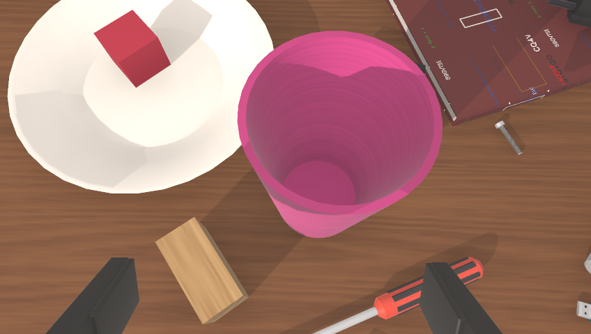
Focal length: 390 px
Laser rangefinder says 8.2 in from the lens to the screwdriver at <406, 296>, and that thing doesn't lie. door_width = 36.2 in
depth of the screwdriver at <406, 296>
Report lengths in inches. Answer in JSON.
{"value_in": 8.2}
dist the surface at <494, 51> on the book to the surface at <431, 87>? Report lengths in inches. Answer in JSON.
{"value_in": 6.4}
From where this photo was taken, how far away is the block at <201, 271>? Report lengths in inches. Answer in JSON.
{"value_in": 7.6}
